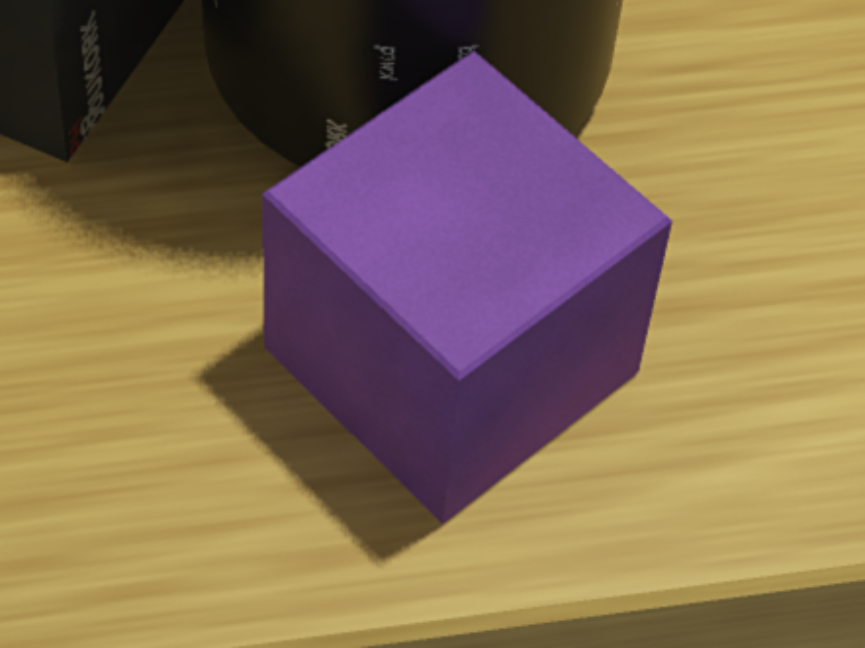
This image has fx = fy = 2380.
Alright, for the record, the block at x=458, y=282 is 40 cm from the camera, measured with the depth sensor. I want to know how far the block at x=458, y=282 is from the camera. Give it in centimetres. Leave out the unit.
40
